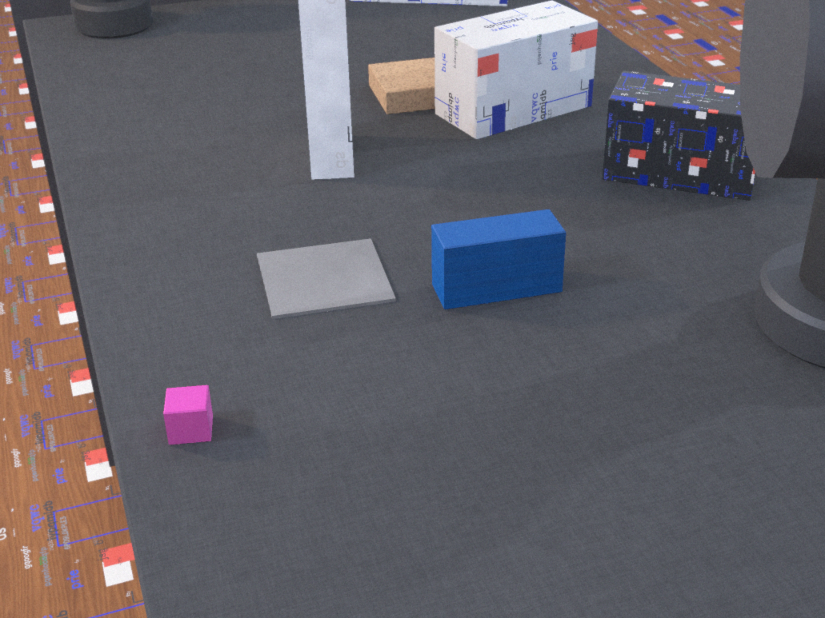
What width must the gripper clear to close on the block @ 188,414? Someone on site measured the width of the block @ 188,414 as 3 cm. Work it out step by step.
Actual size ≈ 3.0 cm, as given
So the width is 3.0 cm.
